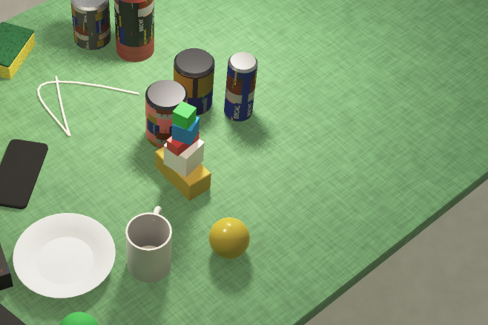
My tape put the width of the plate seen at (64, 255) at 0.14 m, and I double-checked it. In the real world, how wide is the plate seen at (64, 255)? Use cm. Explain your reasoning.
Physical size ≈ 14.0 cm (your figure)
There's nothing to calculate: the width is 14.0 cm.
